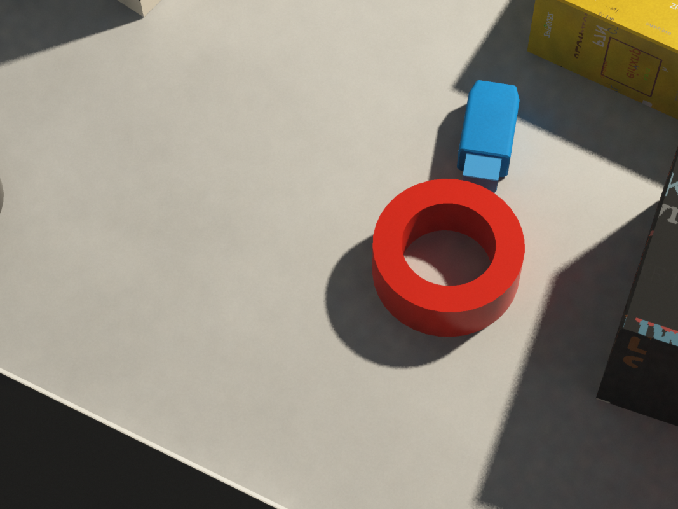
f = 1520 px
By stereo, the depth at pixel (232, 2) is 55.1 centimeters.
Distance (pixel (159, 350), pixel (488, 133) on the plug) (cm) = 13
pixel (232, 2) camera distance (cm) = 55.1
